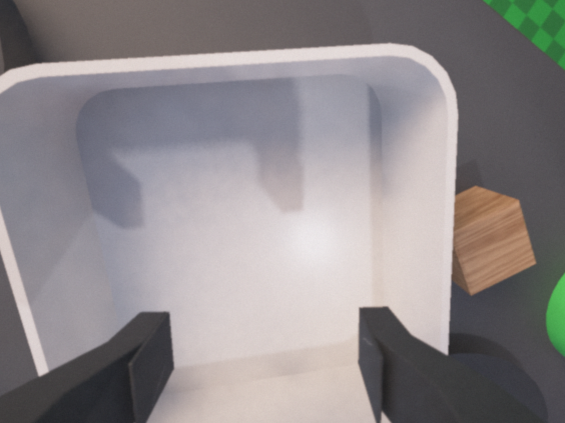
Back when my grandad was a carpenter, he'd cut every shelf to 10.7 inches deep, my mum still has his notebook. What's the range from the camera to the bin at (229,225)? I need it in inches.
The camera is 7.7 inches from the bin at (229,225).

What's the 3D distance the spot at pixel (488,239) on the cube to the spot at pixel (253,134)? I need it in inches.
I get 4.9 inches.

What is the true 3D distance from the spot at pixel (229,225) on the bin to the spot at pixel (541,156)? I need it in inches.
My estimate is 7.1 inches.

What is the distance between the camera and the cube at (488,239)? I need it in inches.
Estimated at 6.9 inches.

